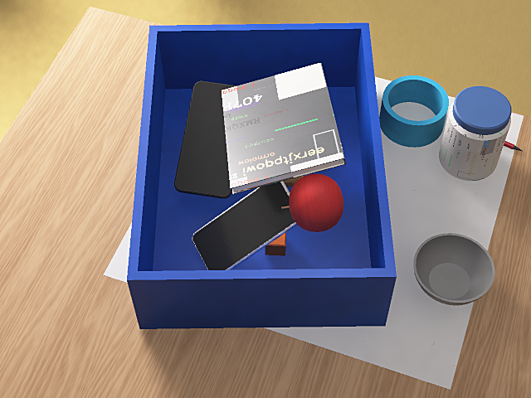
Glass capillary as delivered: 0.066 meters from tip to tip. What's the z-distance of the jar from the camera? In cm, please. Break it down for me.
Real span ≈ 12.8 cm
Edge pixels: (459, 178), (489, 88)
Span in pixels = √((489 - 459)² + (178 - 88)²) = 95 px
Focal length ≈ 900 px
Depth = focal length · real span / span in pixels = 900 · 12.8 / 95 = 121.3 cm
